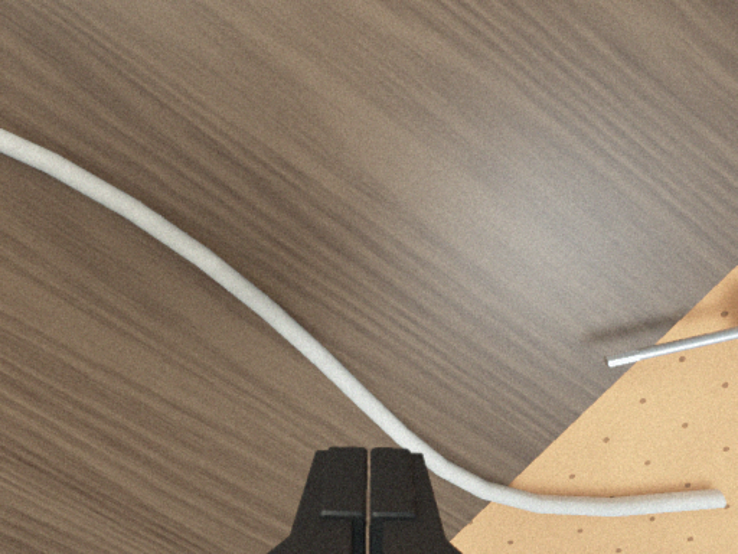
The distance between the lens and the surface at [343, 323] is 16 cm.
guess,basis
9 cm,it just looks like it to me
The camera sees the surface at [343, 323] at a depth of 16 cm.
